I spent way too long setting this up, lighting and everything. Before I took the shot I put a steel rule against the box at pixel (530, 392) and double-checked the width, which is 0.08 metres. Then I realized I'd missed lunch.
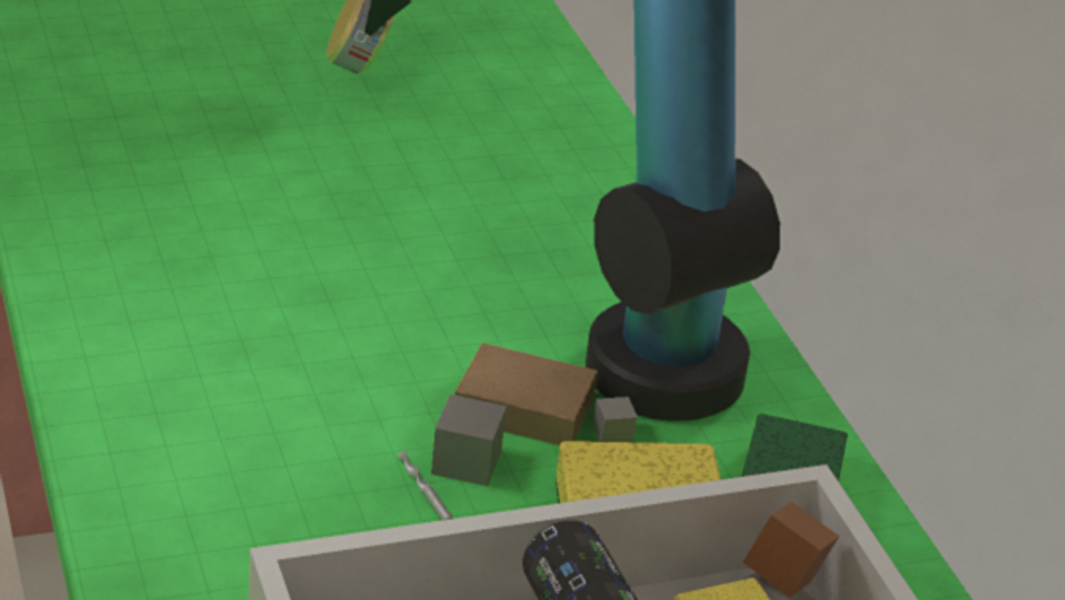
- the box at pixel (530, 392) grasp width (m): 0.08
